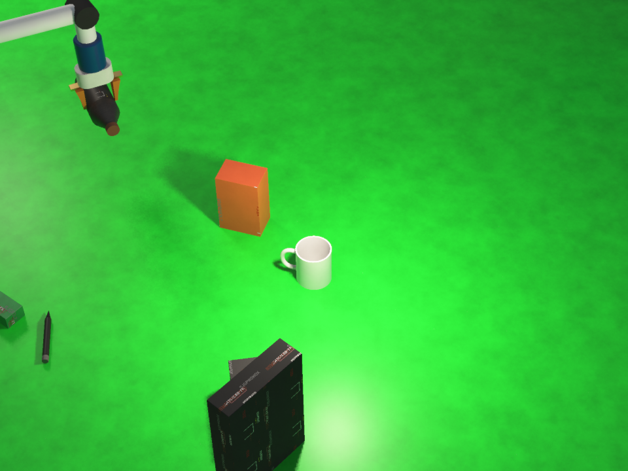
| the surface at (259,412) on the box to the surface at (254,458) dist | 0.13 m |
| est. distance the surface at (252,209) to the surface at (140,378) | 0.47 m |
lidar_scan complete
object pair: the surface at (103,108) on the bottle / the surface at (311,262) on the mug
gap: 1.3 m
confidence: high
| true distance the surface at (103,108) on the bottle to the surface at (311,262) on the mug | 1.3 m |
